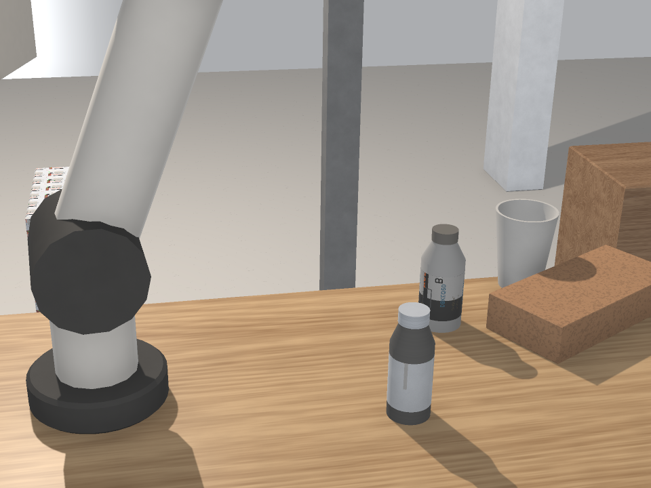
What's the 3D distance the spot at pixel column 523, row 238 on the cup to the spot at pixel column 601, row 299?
12.5 cm
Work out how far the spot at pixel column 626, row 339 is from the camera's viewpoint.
111.5 cm
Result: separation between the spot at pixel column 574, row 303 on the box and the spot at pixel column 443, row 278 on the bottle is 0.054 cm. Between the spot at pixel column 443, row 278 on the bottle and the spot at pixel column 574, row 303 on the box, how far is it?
0.054 cm can't be right. It looks like about 14.9 cm.
